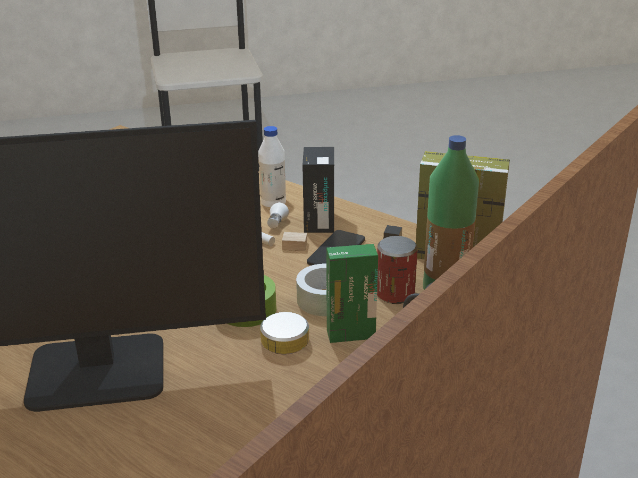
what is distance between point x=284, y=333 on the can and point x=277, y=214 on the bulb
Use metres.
0.43 m
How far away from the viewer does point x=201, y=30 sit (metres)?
4.28 m
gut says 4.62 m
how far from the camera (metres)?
4.28 m
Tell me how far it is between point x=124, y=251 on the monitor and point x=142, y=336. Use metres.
0.24 m
